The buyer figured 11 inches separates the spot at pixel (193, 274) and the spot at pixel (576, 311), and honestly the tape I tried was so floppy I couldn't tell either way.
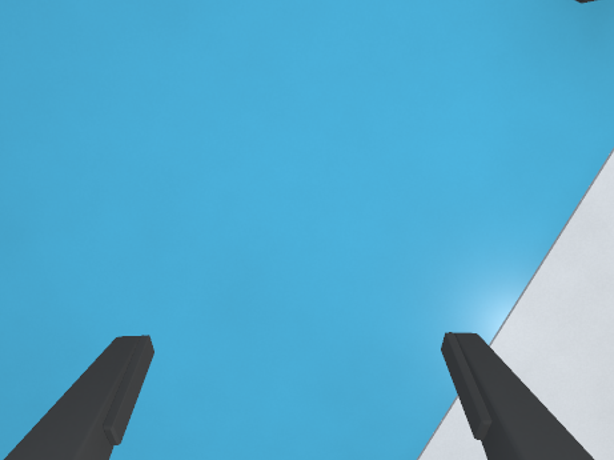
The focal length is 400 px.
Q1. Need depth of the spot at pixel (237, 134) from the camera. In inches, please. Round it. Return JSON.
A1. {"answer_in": 5}

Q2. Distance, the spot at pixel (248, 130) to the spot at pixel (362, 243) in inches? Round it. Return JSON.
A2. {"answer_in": 2}

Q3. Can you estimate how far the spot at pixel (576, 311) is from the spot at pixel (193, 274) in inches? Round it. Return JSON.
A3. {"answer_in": 5}

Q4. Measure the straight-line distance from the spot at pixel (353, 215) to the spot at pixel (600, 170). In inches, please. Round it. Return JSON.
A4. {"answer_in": 3}

